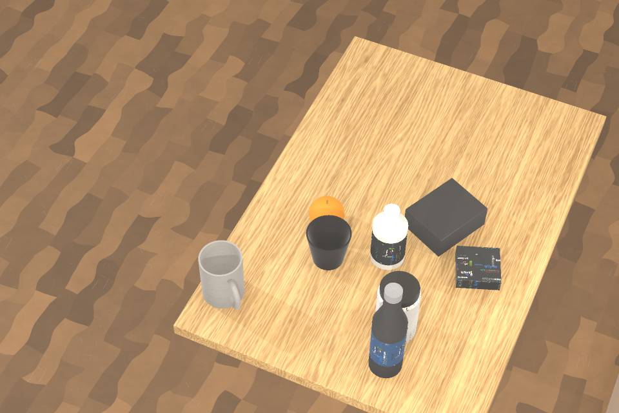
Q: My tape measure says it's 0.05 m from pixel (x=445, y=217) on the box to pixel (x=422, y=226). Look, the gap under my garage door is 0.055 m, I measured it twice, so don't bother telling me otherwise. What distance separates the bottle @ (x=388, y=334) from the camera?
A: Depth: 1.95 m.
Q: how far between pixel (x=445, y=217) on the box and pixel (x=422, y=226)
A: I'll go with the given 0.05 m.
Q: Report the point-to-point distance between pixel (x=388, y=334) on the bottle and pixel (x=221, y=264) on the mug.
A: 0.39 m
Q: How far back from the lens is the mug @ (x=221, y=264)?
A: The camera is 2.17 m from the mug @ (x=221, y=264).
